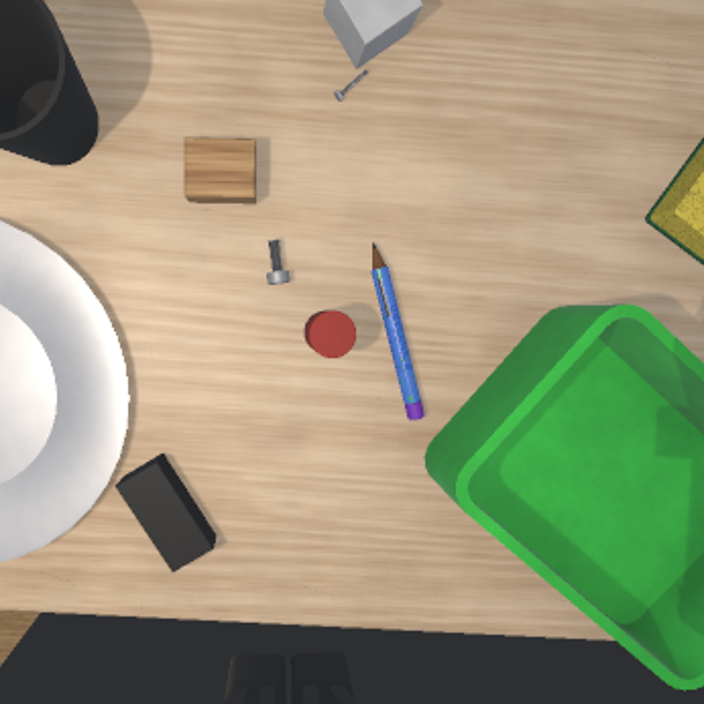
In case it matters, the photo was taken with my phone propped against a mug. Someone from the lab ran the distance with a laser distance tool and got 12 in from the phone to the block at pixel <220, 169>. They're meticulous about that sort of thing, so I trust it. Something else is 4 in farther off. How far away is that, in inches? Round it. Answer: That comes to 16 in.
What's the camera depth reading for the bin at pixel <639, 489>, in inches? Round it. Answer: That's 14 in.
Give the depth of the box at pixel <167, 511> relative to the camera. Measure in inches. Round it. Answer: The depth is 12 in.
